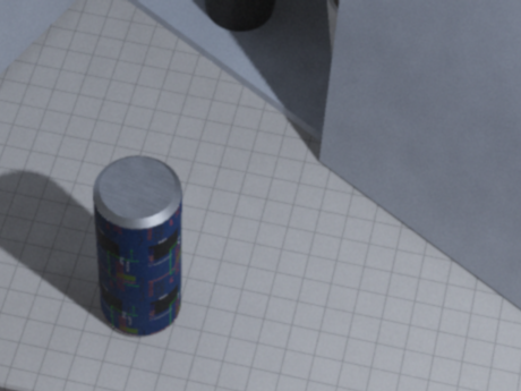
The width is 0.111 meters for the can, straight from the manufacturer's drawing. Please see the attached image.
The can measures 0.111 meters across.
